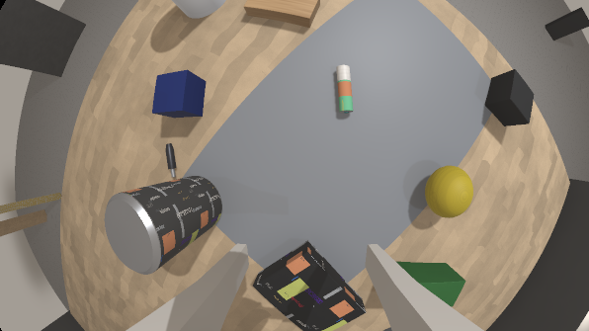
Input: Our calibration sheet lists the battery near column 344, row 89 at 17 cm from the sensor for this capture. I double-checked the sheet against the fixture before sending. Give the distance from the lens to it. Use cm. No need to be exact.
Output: 17 cm
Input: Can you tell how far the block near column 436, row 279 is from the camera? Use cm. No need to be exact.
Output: 15 cm
